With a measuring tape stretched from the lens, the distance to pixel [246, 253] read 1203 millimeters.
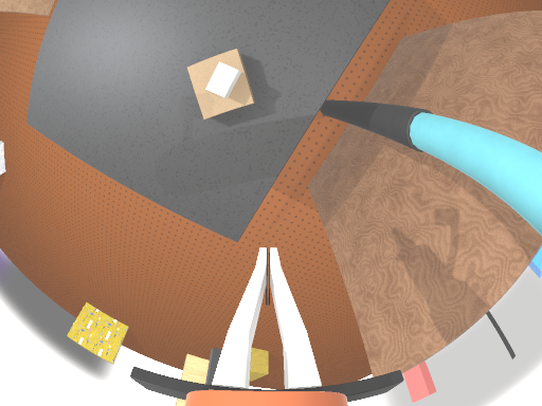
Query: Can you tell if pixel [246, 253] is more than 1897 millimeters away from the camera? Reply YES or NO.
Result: NO.
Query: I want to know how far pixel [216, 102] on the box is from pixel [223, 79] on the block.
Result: Approx. 40 millimeters.
